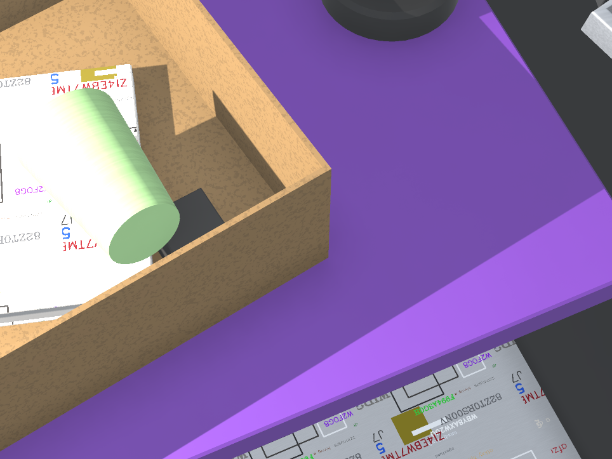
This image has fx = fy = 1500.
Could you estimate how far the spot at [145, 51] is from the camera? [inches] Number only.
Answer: 44
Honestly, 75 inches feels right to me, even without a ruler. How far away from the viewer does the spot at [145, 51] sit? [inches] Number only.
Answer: 44
